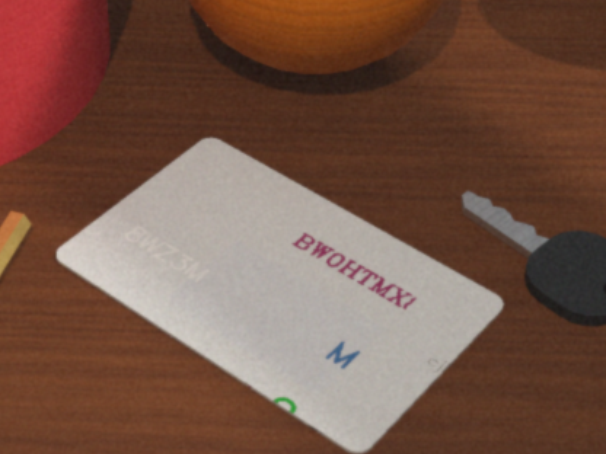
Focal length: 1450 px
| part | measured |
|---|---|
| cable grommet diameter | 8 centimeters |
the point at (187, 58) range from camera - 38 centimeters
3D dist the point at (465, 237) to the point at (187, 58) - 9 centimeters
